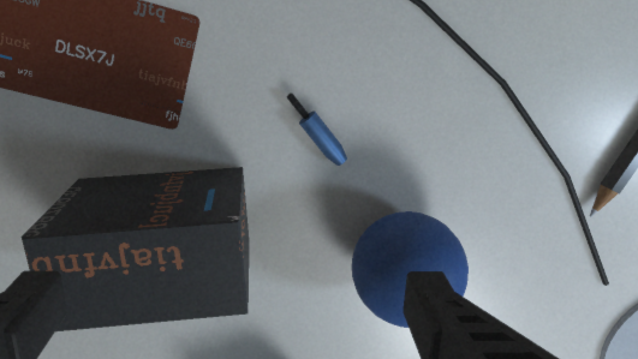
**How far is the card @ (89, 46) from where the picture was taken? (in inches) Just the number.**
8.5

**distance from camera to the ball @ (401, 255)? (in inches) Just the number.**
8.6

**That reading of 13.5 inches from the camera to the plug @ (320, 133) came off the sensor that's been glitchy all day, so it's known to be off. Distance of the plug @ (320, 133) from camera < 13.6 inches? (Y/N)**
Y.

